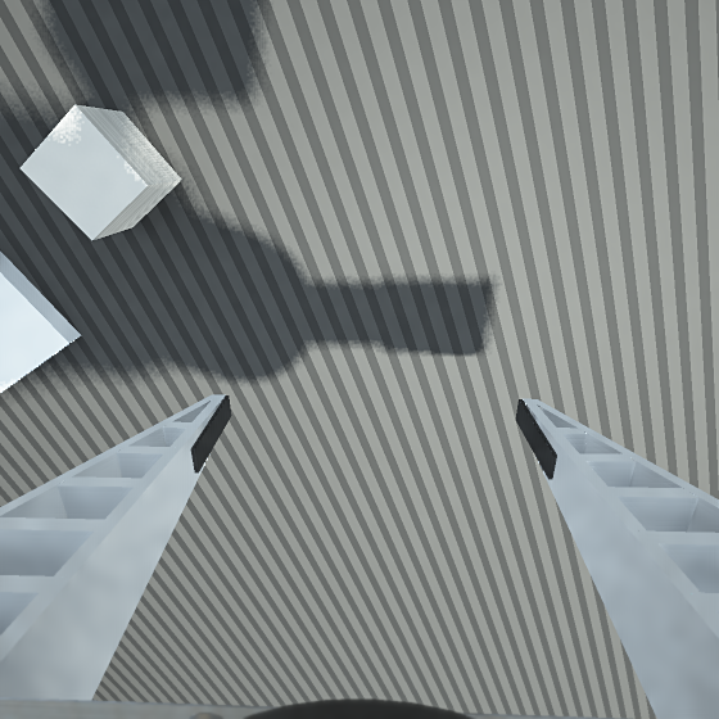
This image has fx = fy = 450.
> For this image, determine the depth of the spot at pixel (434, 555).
Maybe 0.22 m.
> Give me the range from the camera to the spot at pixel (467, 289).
Looks like 0.17 m.
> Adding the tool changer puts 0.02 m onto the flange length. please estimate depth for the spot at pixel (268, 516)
Roughly 0.22 m.
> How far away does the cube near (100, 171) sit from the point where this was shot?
0.13 m or so.
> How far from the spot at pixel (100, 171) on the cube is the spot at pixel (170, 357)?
0.08 m
